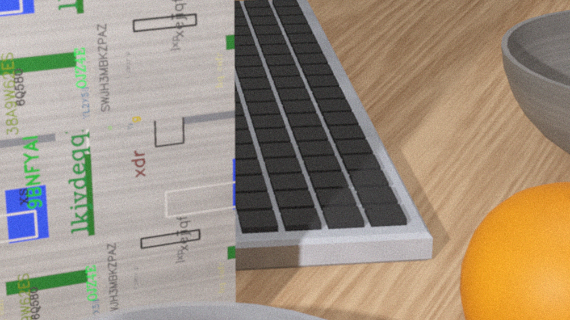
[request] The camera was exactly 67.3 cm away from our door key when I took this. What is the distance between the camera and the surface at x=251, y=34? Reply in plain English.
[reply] Estimated at 83.4 cm.
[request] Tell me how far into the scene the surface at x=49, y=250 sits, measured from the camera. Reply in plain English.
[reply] Estimated at 48.6 cm.
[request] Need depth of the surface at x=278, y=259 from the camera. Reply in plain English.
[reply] That's 58.6 cm.
